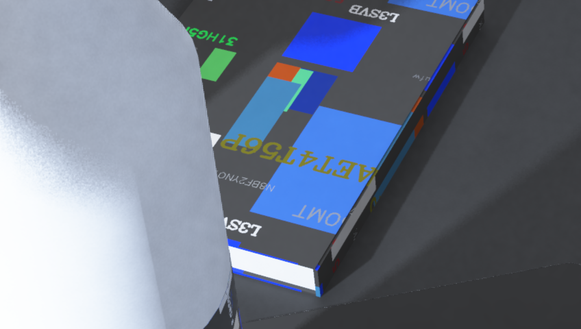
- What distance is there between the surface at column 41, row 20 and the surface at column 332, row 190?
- I'd say 326 millimetres.
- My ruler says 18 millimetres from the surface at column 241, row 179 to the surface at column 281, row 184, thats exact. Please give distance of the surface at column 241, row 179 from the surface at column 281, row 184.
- Straight line: 18 millimetres.
